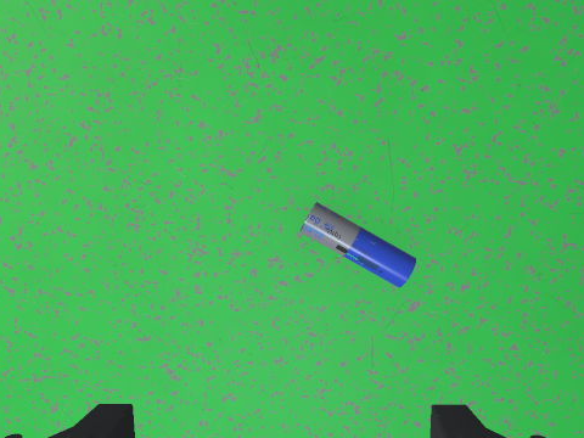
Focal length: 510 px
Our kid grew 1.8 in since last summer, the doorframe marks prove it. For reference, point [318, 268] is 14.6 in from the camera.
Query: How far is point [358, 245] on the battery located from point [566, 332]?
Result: Around 6.6 in
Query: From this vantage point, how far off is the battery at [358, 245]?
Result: Around 13.4 in
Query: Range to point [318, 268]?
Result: 14.6 in
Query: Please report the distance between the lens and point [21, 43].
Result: Around 14.3 in
